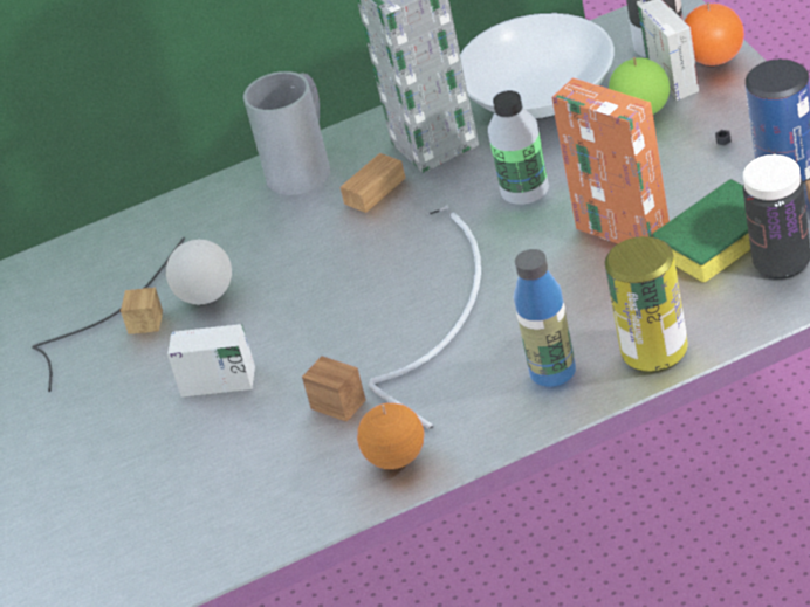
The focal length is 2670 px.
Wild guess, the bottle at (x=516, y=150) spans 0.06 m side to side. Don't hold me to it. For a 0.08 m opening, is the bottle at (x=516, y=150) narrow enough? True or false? true
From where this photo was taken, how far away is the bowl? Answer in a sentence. The bowl sits 3 m from the camera.
